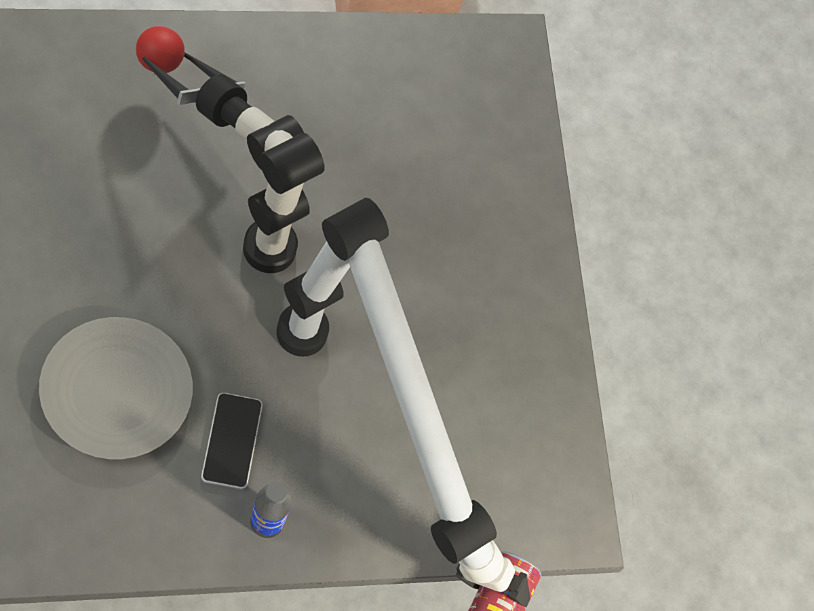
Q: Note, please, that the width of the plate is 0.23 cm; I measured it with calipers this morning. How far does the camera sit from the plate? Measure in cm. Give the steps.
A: 0.23 cm can't be right, so I'll go by the picture.
Actual size ~ 22.8 cm
Opposite edges: (39, 387), (192, 387)
Size in the image = 192 - 39 = 153 px
Focal length ~ 1750 px
Distance = focal length * actual size / size in the image = 1750 * 22.8 / 153 = 260.8 cm
